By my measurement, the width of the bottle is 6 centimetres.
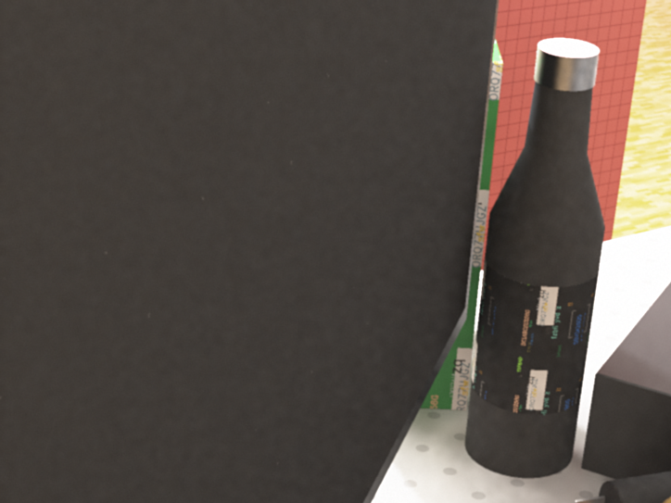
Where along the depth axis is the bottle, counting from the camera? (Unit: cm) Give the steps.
True span ≈ 6.0 cm (given)
Edges: (485, 252), (600, 264)
Span in pixels = sqrt((600 - 485)^2 + (264 - 252)^2) = 116 px
Focal length ≈ 1560 px
Distance from the camera = focal length * true span / span in pixels = 1560 * 6.0 / 116 = 80.7 cm
